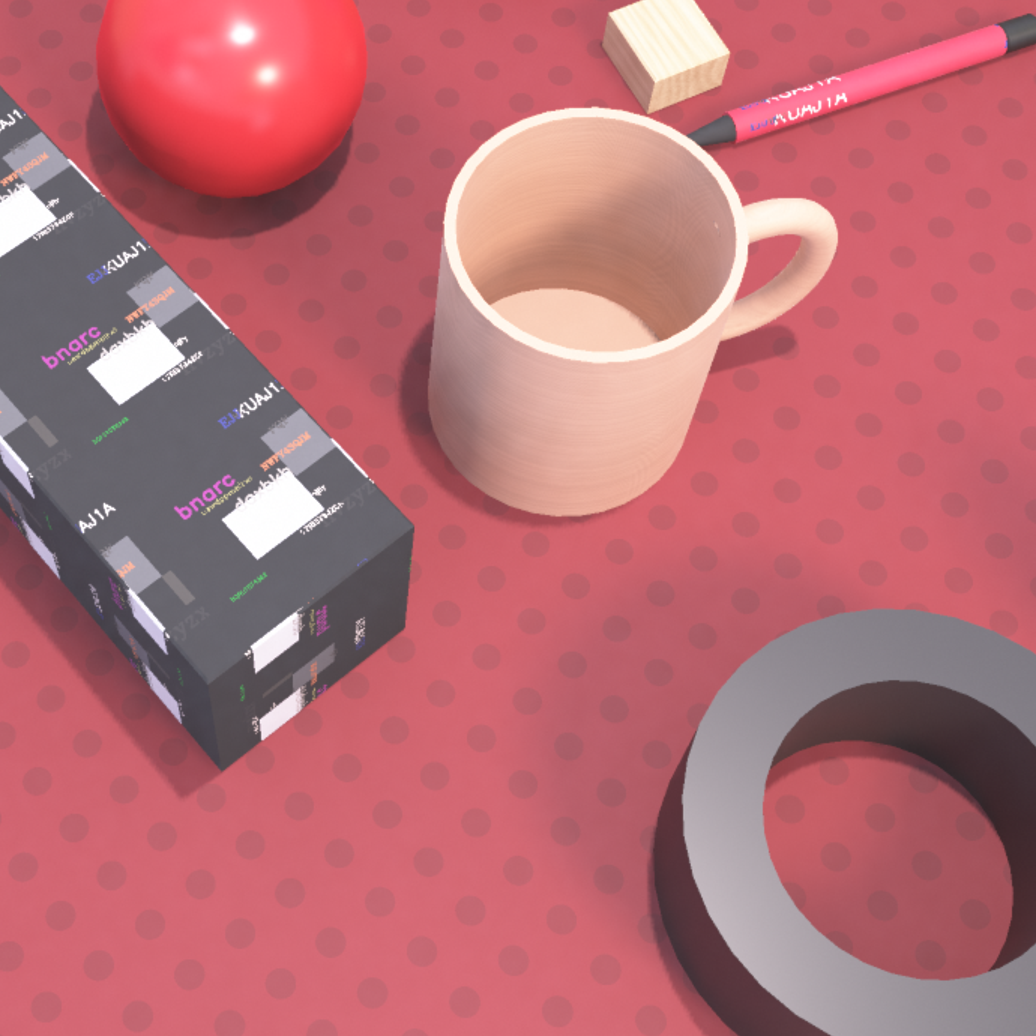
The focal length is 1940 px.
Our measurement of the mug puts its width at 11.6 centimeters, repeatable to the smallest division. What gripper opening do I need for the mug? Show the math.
True size = 11.6 cm (from the question)
Answer: 11.6 cm
